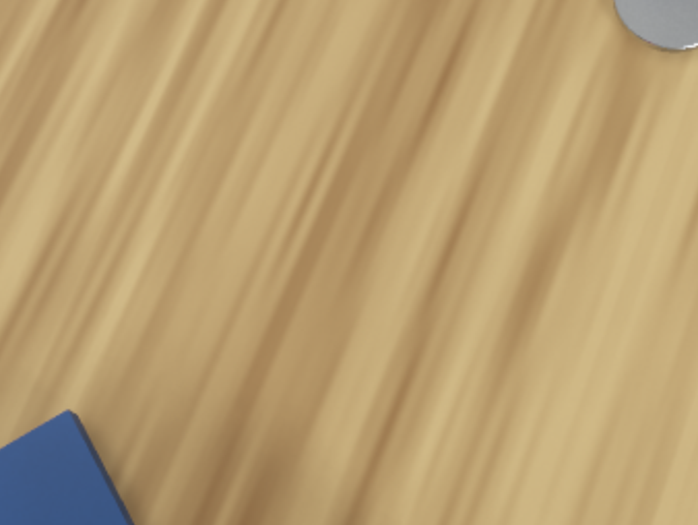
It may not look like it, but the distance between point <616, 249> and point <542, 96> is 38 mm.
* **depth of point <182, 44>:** 264 mm
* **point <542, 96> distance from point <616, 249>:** 38 mm
